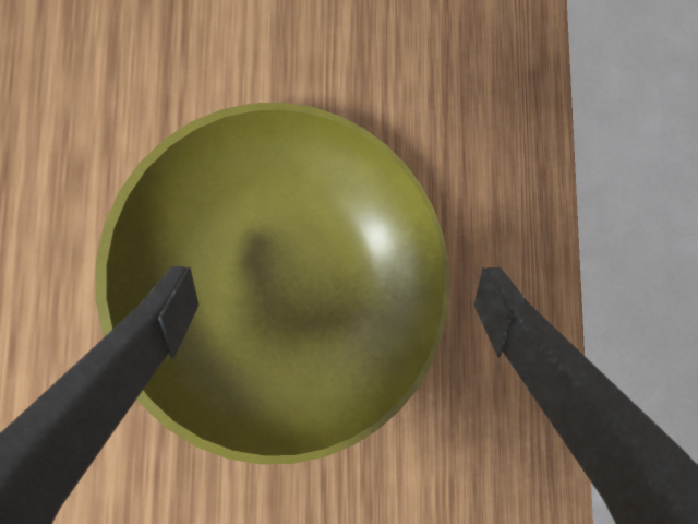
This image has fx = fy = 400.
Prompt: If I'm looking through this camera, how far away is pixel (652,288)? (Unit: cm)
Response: 142.2 centimeters

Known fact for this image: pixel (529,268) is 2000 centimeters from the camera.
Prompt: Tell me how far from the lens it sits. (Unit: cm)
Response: It looks closer to 24.8 centimeters, so I'd double-check that 2000 centimeters.

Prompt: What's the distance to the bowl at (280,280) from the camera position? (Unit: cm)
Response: 18.2 centimeters

